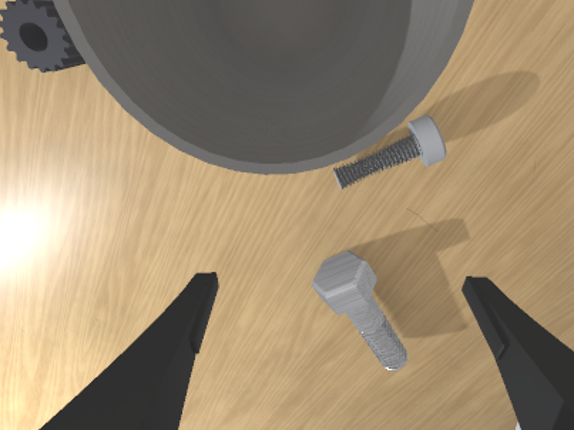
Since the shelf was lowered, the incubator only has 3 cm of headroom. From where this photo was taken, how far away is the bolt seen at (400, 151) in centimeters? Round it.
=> 15 cm
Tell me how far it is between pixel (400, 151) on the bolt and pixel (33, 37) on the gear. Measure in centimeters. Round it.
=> 16 cm
